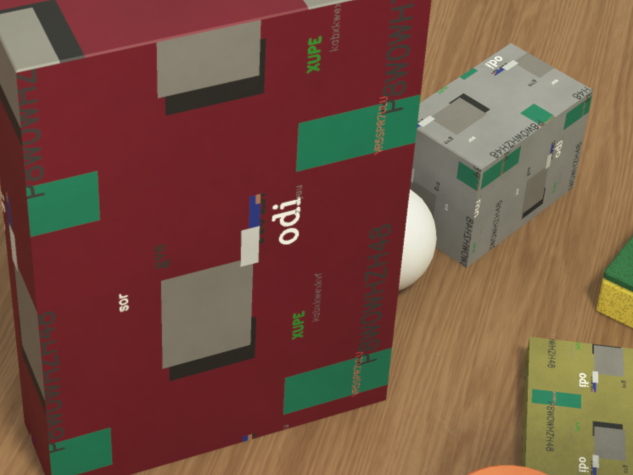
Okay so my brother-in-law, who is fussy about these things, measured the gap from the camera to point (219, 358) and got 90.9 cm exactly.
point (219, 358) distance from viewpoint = 90.9 cm
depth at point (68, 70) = 74.3 cm
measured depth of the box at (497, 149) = 103.1 cm
